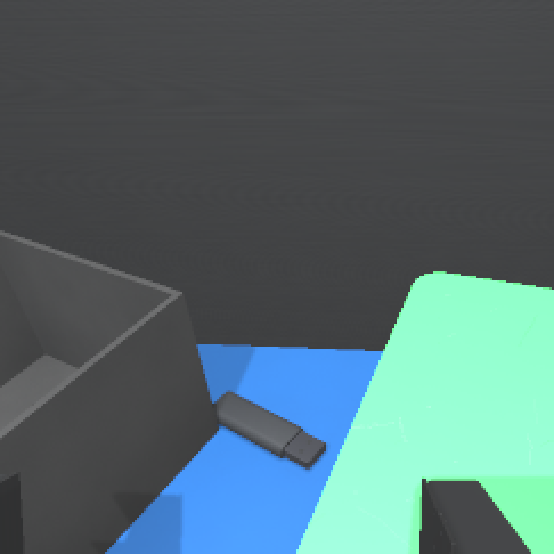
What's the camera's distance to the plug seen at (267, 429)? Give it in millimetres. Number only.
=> 230
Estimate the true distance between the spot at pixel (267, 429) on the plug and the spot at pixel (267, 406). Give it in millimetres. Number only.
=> 21
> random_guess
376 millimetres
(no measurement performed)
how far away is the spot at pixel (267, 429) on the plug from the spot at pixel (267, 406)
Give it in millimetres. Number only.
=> 21
